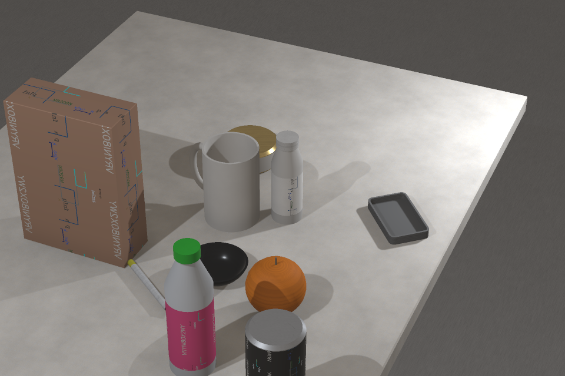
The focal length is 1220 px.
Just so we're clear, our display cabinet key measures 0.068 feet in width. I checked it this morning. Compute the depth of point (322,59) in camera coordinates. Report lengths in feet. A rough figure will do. 7 feet
